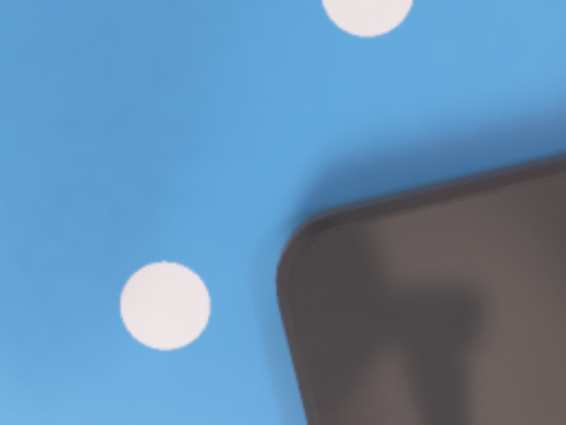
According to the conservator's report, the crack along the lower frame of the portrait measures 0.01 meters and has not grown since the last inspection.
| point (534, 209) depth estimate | 0.17 meters |
